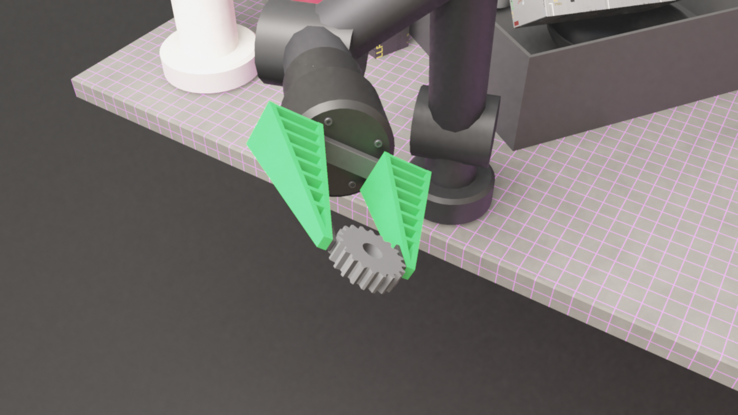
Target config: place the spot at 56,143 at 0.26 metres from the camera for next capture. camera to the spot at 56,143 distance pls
~2.19 metres
